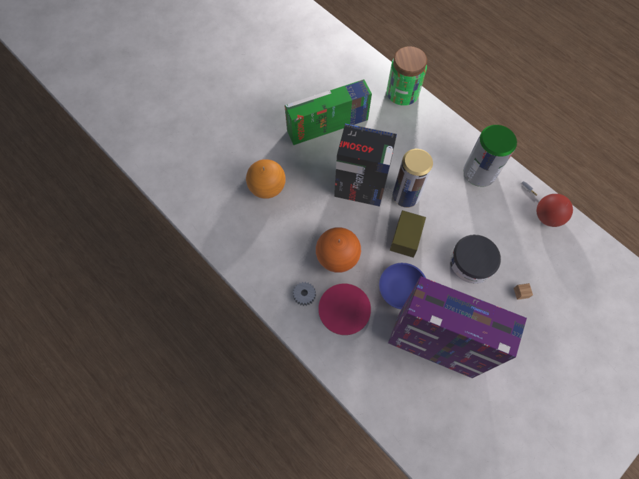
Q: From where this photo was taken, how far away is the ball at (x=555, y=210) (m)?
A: 0.948 metres.
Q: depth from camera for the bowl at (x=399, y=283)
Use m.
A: 0.951 metres.
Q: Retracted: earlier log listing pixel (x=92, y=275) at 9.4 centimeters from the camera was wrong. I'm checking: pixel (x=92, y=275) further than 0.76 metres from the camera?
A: Yep.
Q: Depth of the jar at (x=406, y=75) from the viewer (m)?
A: 1.014 metres.
